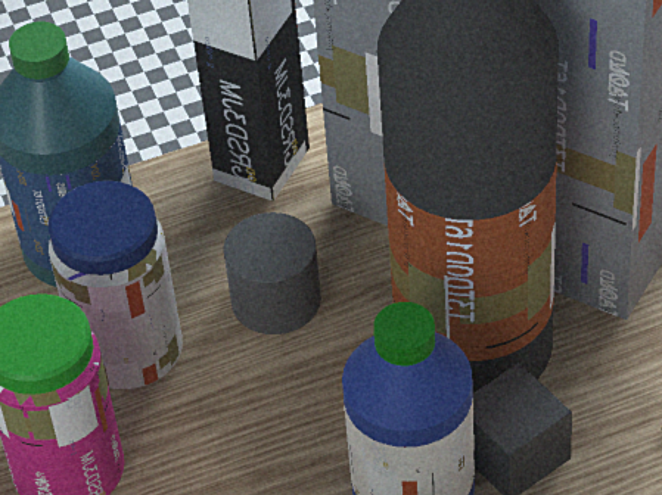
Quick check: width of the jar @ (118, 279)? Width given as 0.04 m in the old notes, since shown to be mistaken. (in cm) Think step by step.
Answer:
Distance from the camera ≈ 126.6 cm
Edges: (60, 297), (170, 272)
Size in pixels = √((170 - 60)² + (297 - 272)²) = 113 px
Focal length ≈ 2390 px
Physical size = distance from the camera · size in pixels / focal length = 126.6 · 113 / 2390 = 6.0 cm
